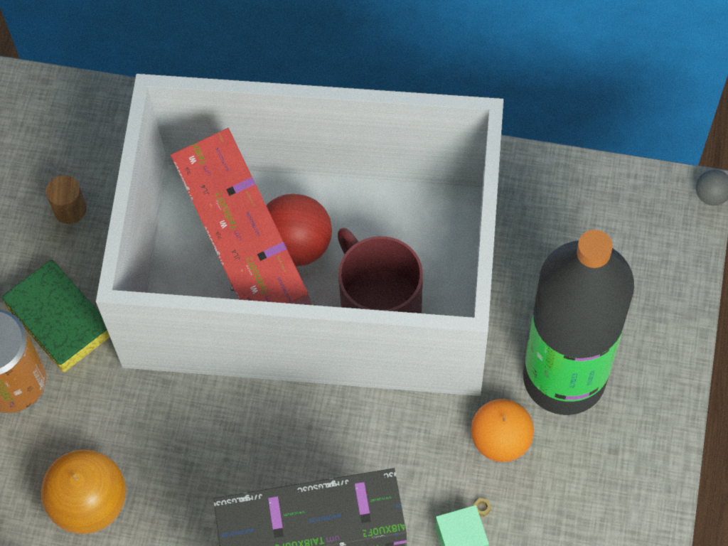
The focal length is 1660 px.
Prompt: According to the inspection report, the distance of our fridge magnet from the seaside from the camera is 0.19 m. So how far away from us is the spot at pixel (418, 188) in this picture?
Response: about 1.85 m

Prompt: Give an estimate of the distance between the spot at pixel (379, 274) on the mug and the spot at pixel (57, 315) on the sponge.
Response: about 0.35 m

